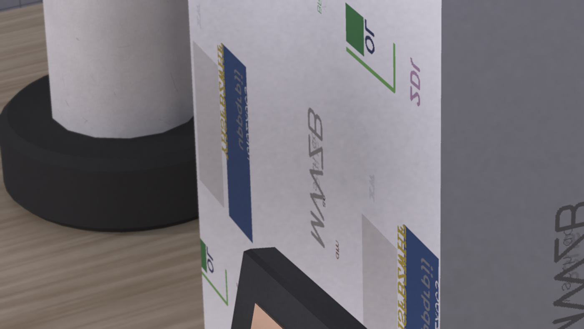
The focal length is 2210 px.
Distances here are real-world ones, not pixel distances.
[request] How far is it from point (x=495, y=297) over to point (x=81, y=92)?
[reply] 0.386 m.
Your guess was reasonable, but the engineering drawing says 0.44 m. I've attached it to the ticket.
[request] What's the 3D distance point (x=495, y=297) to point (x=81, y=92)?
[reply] 0.44 m.
